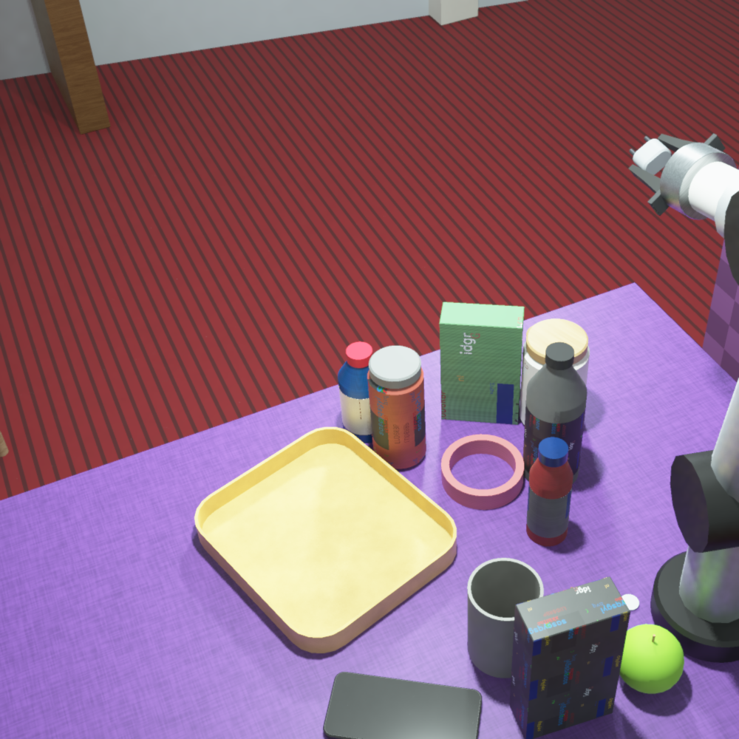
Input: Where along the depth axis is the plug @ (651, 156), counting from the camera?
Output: 1.077 metres
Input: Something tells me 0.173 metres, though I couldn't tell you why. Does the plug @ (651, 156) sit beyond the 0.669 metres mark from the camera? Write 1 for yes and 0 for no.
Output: 1
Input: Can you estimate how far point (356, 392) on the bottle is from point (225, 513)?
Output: 0.203 metres
